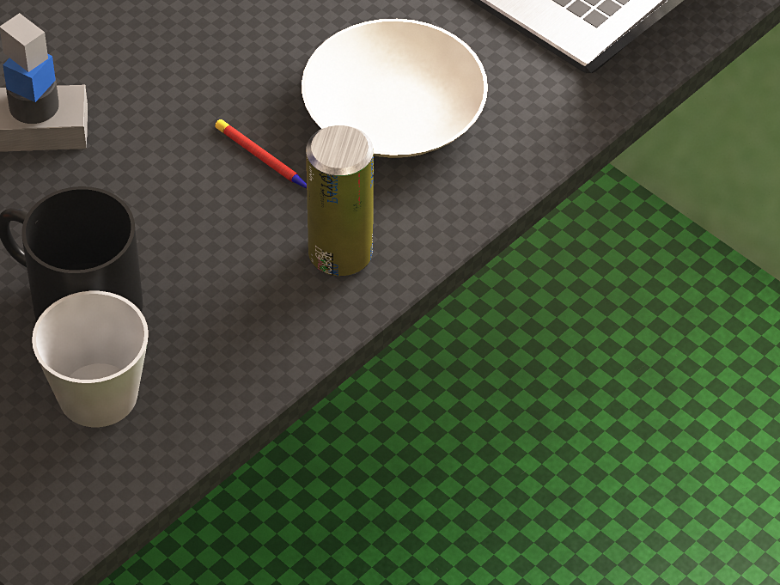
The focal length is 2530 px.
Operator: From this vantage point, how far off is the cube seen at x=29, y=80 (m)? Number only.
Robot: 2.09
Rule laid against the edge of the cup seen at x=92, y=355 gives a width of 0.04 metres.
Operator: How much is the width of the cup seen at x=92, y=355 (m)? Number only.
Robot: 0.04
